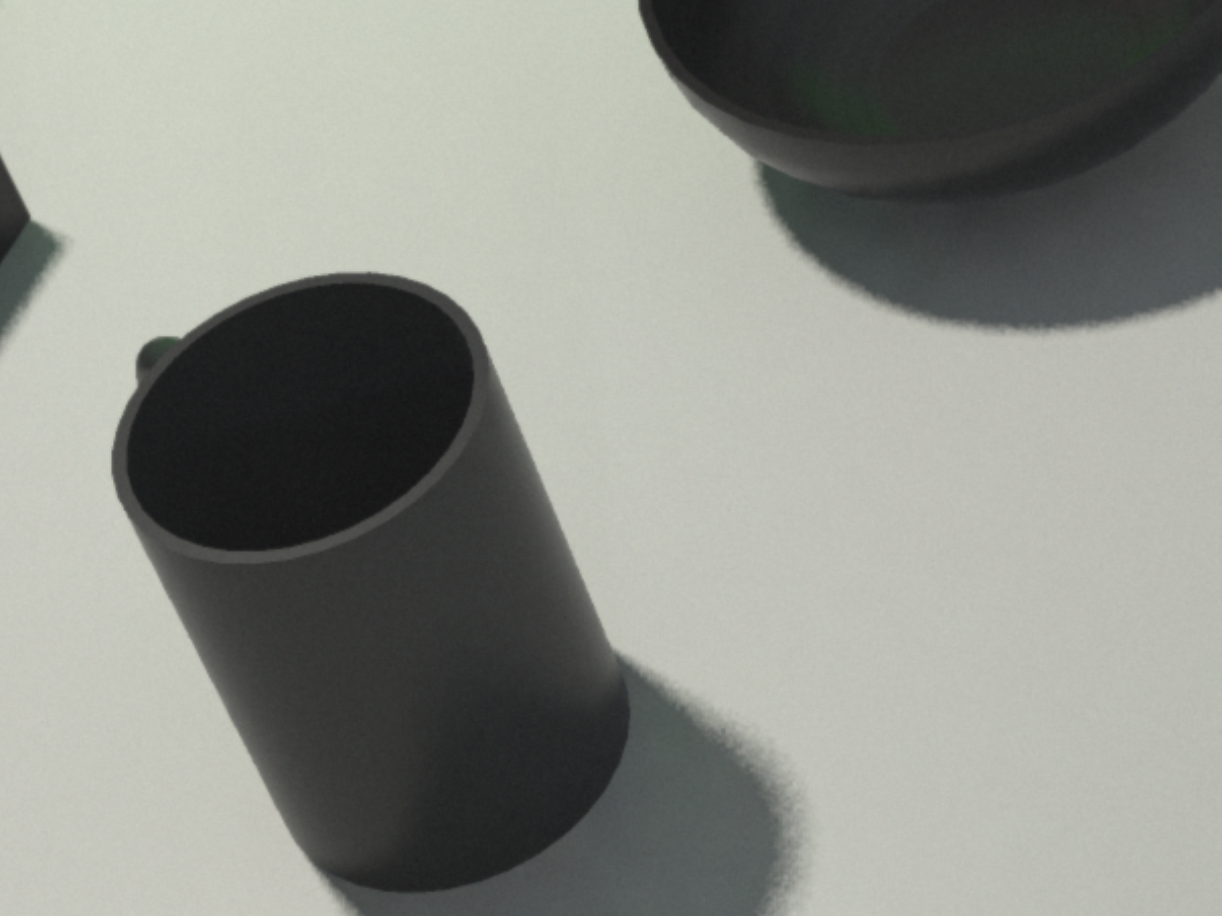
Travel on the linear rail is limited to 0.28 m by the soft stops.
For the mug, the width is 0.07 m.
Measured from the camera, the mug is 0.83 m away.
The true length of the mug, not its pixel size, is 0.13 m.
